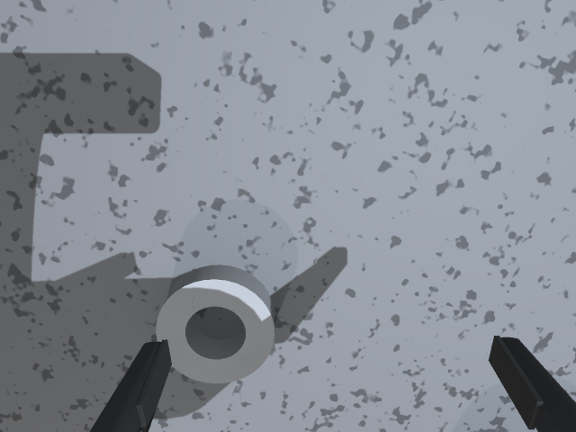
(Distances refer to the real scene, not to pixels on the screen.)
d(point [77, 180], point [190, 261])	71 millimetres
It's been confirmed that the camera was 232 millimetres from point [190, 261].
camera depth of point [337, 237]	231 millimetres
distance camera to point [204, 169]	218 millimetres
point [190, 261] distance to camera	232 millimetres
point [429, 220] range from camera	230 millimetres
